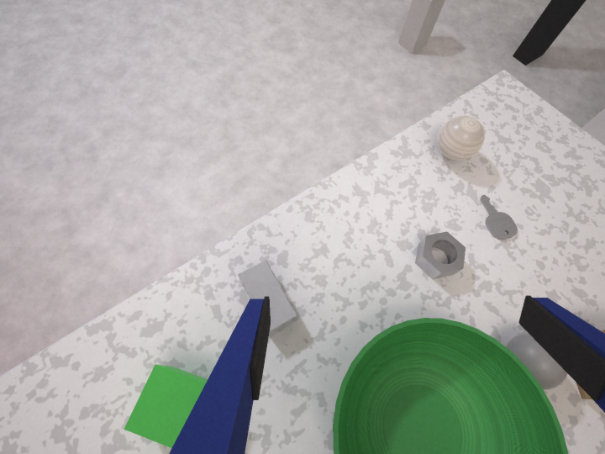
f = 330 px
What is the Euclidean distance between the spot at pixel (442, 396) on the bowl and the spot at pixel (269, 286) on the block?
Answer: 142 millimetres
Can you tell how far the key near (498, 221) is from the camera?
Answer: 291 millimetres
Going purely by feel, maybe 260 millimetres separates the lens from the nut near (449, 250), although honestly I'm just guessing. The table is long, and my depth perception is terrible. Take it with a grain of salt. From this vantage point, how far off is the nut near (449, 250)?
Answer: 272 millimetres
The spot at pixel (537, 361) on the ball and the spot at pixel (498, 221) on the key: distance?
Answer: 122 millimetres
